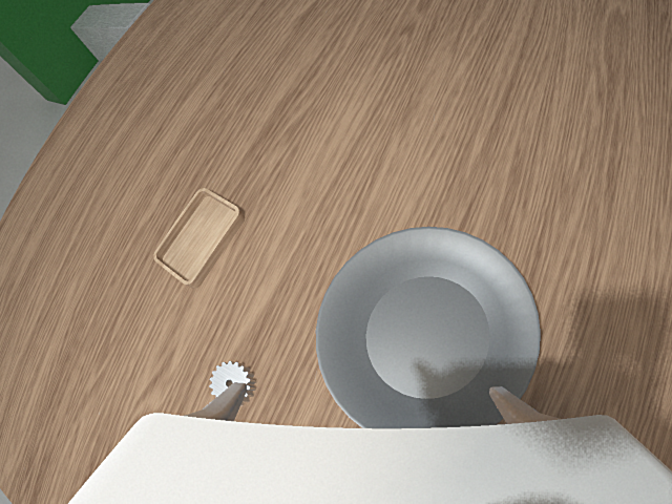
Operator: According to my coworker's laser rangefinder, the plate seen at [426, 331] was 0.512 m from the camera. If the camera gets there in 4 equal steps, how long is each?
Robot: 0.128 m
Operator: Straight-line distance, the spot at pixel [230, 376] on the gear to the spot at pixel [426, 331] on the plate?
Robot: 0.253 m
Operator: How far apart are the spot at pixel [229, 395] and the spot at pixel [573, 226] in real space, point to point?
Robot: 0.512 m
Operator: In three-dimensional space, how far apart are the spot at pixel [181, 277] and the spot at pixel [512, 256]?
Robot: 0.455 m
